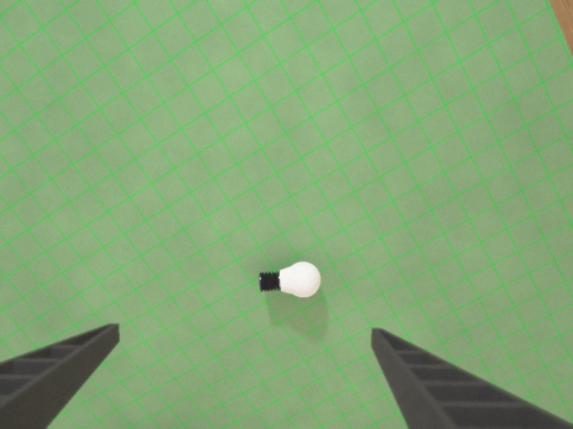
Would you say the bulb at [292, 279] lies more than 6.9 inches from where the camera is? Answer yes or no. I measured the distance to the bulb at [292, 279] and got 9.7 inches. yes
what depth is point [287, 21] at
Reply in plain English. Relative to the camera, point [287, 21] sits at a depth of 9 inches.
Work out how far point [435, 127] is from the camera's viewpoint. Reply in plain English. The depth of point [435, 127] is 9.5 inches.
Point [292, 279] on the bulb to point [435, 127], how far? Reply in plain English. Going straight from point [292, 279] on the bulb to point [435, 127] covers 5.3 inches.
